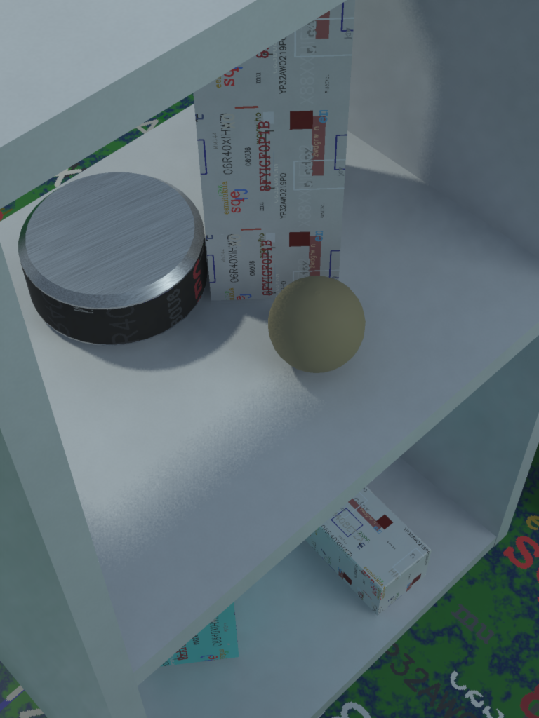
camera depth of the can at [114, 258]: 48 cm
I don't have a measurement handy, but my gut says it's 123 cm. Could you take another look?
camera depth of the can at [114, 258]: 48 cm
